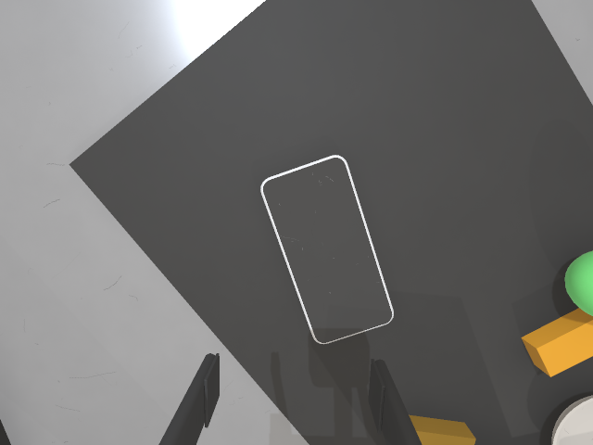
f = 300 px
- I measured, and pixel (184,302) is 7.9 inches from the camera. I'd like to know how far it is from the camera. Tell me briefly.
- The distance between the lens and pixel (184,302) is 7.9 inches.
